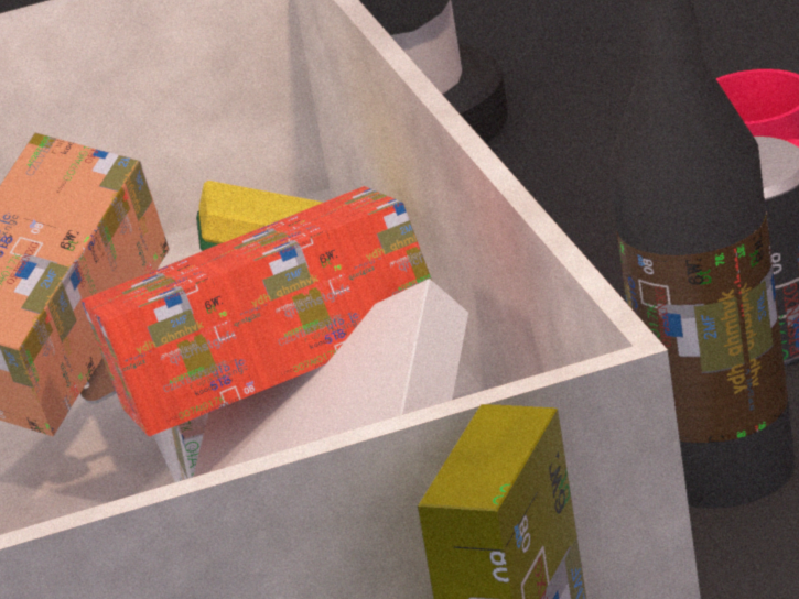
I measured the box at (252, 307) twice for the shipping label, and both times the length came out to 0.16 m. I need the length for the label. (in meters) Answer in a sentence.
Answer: The longest visible dimension of the box at (252, 307) is 0.16 m.
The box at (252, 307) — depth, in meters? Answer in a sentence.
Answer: Along the camera's viewing axis, the box at (252, 307) is 1.73 m out.
